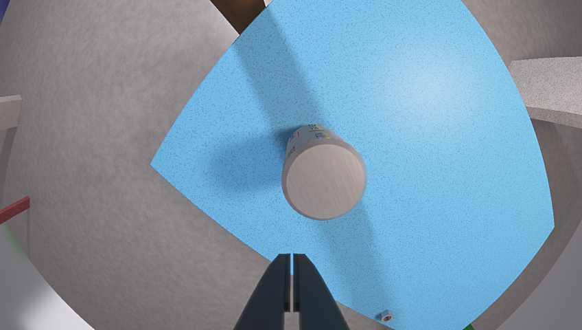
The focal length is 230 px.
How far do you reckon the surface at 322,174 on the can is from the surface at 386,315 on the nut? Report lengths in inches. about 14.9 inches
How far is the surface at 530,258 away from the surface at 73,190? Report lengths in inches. about 109.5 inches
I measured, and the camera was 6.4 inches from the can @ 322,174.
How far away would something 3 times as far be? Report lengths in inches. 19.2 inches
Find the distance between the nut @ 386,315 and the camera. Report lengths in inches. about 13.7 inches
